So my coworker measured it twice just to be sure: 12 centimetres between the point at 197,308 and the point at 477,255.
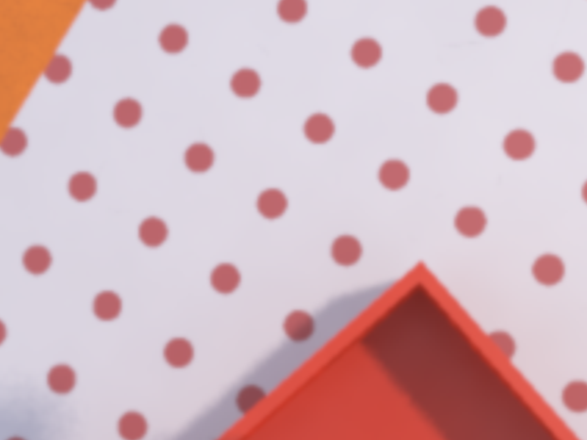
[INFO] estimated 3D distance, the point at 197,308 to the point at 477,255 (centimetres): 12
